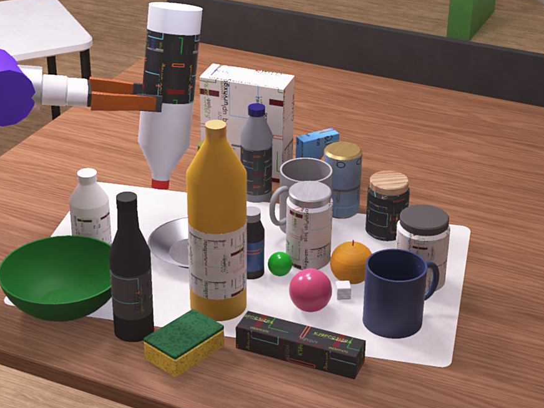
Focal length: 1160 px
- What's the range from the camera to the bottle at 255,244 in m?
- Roughly 1.84 meters
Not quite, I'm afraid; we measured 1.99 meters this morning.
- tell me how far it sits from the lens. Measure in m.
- 1.99 meters
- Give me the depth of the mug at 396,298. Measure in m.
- Roughly 1.84 meters
